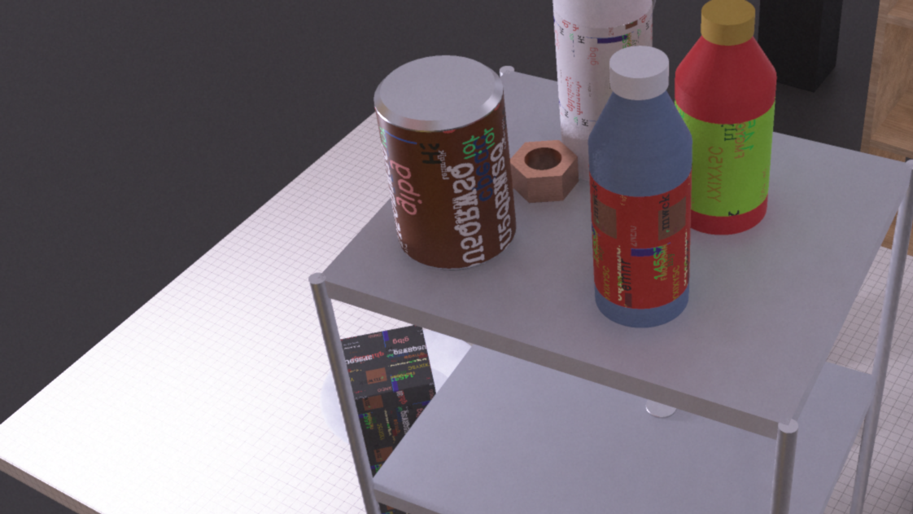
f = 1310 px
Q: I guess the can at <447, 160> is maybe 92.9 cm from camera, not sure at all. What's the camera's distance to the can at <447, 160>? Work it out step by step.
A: Actual span: about 12.6 cm
Endpoints: (432, 56), (467, 268)
Apparent span = sqrt((467 - 432)^2 + (268 - 56)^2) = 215 px
Depth = focal length * actual span / apparent span = 1310 * 12.6 / 215 = 76.8 cm
